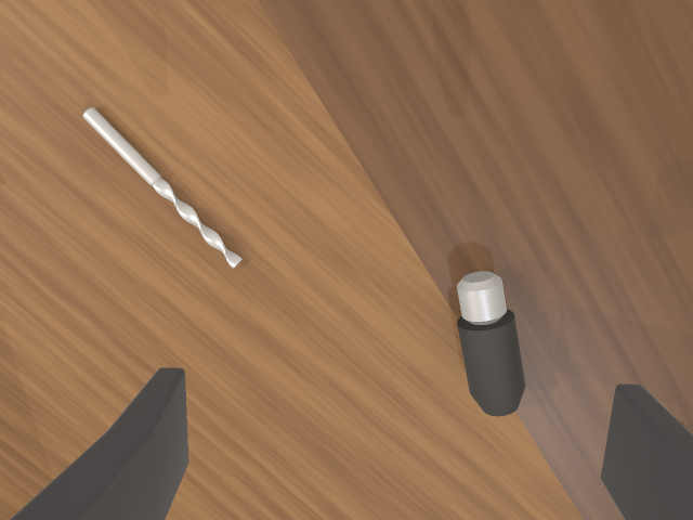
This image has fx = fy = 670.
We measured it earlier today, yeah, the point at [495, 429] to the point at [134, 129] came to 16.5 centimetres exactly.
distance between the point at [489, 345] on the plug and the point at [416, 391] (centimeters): 4
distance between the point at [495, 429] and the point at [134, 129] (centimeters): 16.5
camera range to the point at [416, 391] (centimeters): 24.2
